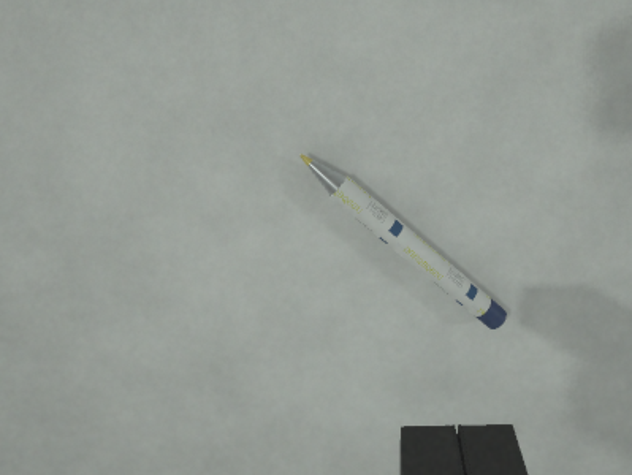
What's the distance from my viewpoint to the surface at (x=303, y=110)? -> Roughly 212 mm.
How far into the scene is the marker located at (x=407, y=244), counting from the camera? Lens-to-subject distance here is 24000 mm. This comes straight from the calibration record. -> That 24000 mm doesn't fit this picture. I'd estimate 223 mm.
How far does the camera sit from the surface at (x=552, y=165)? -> Roughly 208 mm.
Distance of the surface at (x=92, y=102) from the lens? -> Roughly 224 mm.
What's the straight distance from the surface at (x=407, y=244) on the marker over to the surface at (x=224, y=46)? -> Roughly 120 mm.
